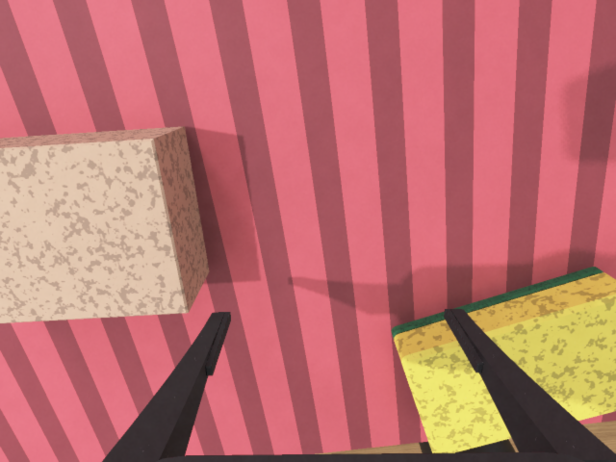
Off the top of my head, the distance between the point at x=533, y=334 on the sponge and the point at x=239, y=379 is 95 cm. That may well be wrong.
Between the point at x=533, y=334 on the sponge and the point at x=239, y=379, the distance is 16 cm.
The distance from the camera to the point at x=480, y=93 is 17 cm.
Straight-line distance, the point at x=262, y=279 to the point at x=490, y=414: 14 cm.
